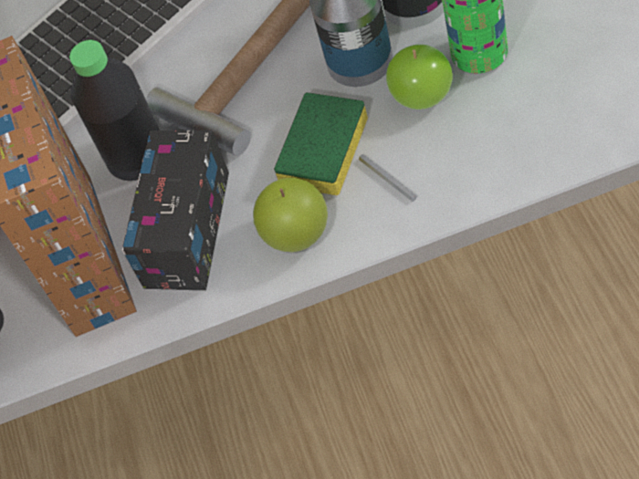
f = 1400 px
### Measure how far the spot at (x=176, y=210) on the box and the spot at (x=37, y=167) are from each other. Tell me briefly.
Somewhere around 16.7 centimetres.

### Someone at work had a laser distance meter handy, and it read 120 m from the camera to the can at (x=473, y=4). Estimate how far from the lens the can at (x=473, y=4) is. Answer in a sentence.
120 m can't be right. It looks like about 122.8 centimetres.

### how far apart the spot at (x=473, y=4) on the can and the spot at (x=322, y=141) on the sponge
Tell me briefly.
roughly 18 centimetres

